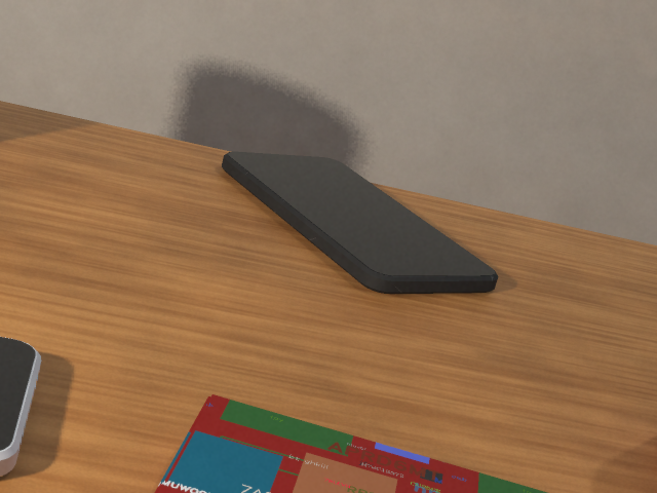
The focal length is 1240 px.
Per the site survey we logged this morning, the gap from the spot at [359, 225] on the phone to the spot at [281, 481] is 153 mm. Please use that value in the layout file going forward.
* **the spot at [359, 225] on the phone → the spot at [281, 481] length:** 153 mm.
